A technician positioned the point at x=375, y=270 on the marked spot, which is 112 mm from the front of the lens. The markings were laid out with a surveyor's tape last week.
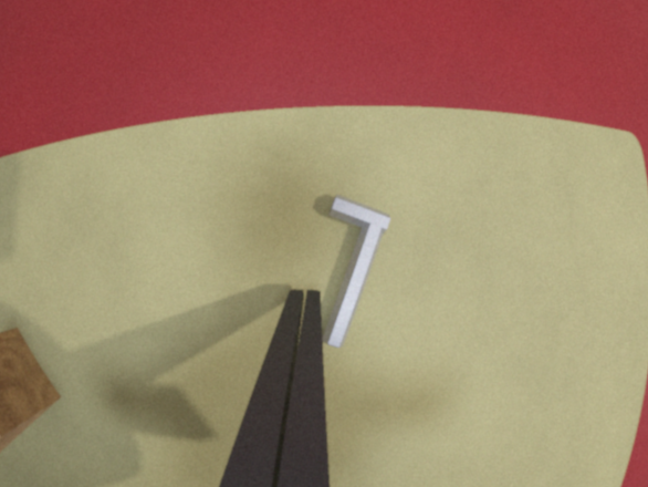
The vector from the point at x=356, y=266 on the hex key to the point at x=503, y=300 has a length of 59 mm.
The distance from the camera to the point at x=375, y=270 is 112 mm.
